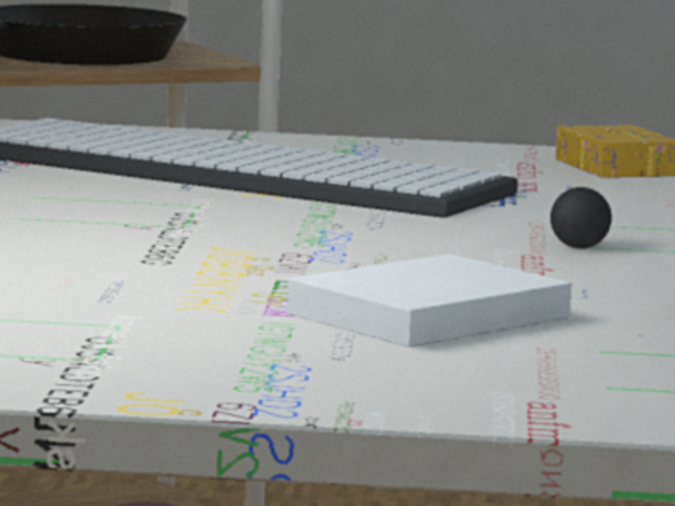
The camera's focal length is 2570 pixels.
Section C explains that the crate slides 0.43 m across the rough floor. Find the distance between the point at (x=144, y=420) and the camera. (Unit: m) 1.28 m.
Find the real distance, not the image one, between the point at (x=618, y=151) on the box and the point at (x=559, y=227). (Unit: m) 0.33 m.
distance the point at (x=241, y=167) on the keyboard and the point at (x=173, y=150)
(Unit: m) 0.09 m.
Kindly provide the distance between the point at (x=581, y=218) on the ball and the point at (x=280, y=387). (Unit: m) 0.44 m.
